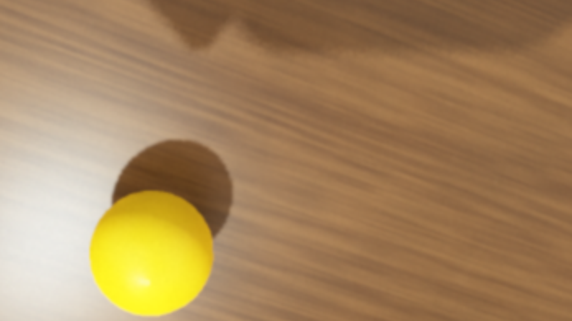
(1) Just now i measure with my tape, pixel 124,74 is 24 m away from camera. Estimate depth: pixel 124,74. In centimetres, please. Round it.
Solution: About 24 cm, going by the photo. Is 24 m a typo?
